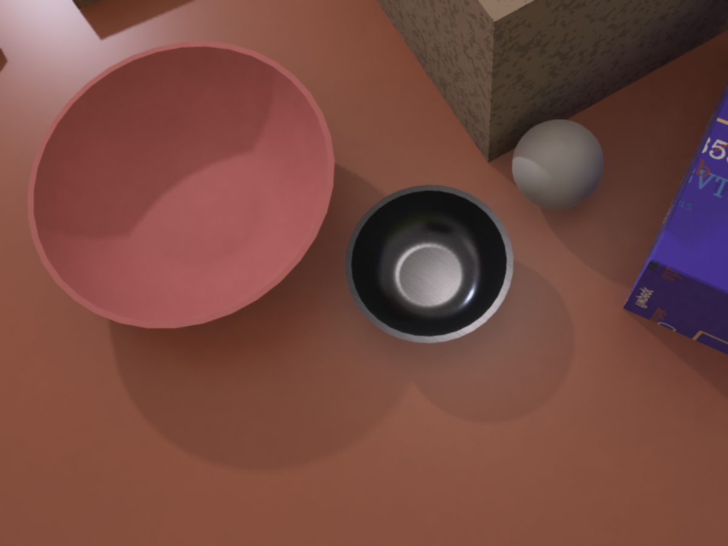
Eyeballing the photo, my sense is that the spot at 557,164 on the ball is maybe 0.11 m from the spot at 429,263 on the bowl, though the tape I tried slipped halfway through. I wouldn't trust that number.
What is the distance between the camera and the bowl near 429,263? Approx. 0.423 m
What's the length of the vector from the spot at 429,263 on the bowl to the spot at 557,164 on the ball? Approx. 0.078 m
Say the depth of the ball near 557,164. Approx. 0.393 m
